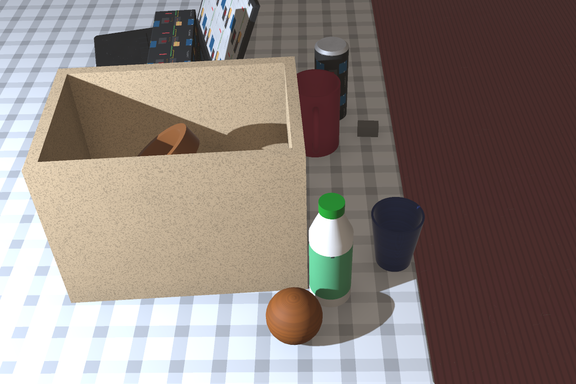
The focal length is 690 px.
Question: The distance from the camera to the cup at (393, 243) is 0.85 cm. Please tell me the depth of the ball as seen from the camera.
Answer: 0.778 meters

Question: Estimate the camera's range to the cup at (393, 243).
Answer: Roughly 0.855 meters. The 0.85 cm figure must have the wrong number or unit.

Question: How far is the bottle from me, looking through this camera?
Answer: 0.793 meters

